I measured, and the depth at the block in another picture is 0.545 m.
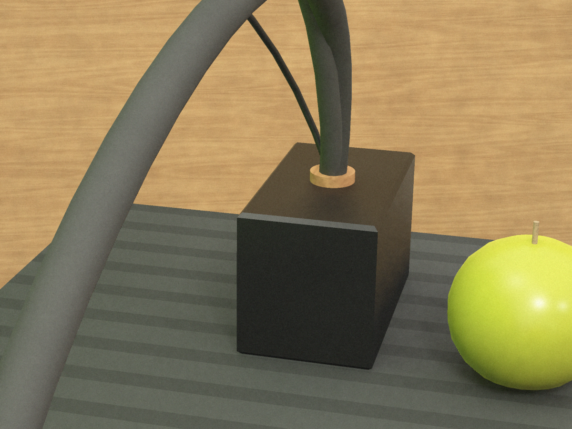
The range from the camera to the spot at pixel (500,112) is 2.671 m.
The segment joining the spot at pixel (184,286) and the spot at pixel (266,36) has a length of 0.153 m.
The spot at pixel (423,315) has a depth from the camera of 0.644 m.
